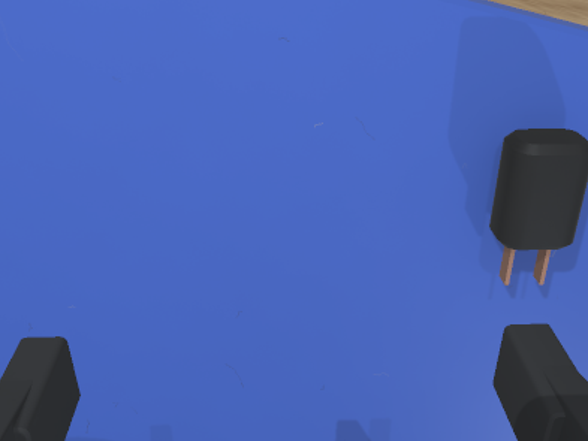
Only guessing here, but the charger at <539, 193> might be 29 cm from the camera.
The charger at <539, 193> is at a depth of 20 cm.
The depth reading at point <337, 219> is 23 cm.
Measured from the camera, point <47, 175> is 22 cm away.
